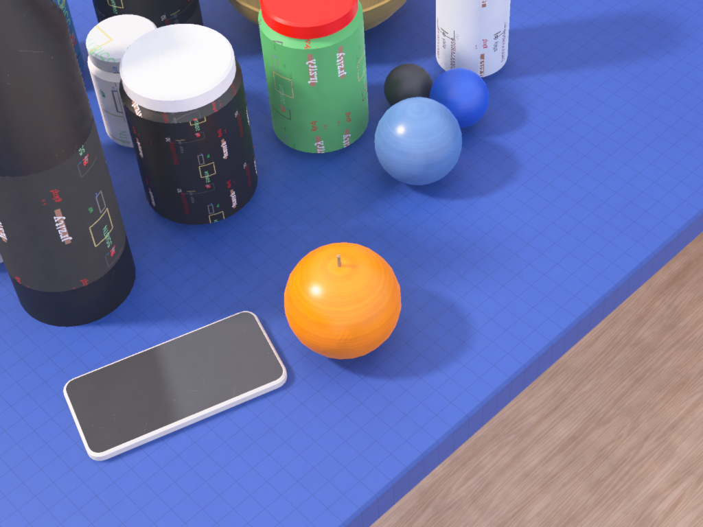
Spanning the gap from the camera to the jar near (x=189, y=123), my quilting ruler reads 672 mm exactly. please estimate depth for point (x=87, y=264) approx. 664 mm
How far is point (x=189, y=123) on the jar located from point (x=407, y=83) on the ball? approx. 154 mm
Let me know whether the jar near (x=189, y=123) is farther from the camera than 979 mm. no
